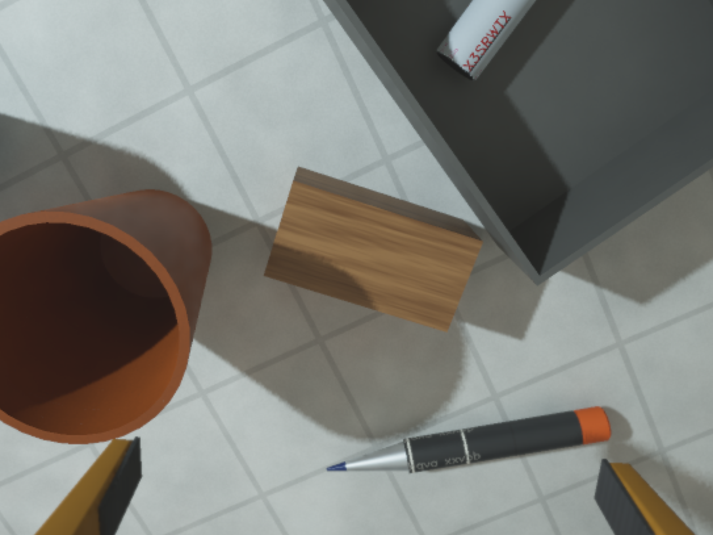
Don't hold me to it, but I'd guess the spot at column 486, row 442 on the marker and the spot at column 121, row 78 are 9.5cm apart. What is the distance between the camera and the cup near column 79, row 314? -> 24cm
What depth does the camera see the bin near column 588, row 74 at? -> 25.7cm
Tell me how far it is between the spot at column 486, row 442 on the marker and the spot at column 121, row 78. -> 21.3cm
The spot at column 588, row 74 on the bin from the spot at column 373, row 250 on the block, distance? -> 10.9cm
